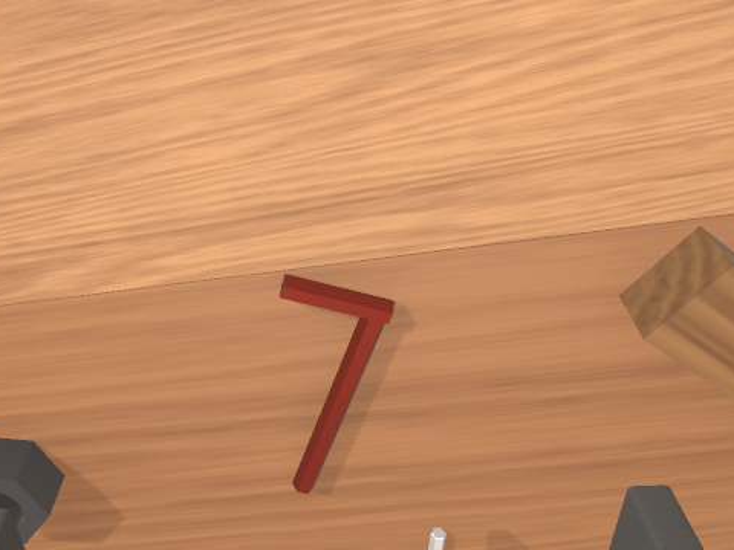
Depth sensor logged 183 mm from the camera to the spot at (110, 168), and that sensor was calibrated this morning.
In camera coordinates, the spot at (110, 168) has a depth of 183 mm.
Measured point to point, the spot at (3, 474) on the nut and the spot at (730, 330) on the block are 216 mm apart.
